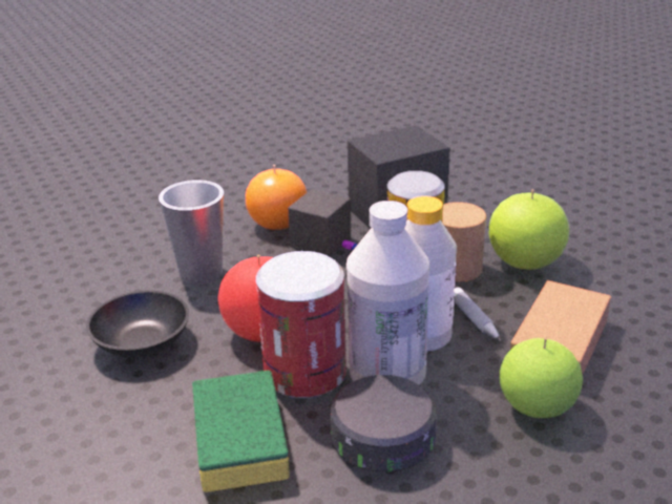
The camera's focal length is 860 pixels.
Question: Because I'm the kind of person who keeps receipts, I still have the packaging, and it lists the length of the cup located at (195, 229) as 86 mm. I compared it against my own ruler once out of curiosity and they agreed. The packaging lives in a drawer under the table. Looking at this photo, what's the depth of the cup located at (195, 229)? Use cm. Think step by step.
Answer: Real span = 8.6 cm (as stated)
Opposite edges: (191, 181), (191, 284)
Span in the image = 284 - 181 = 103 px
Distance = focal length · real span / span in the image = 860 · 8.6 / 103 = 71.8 cm
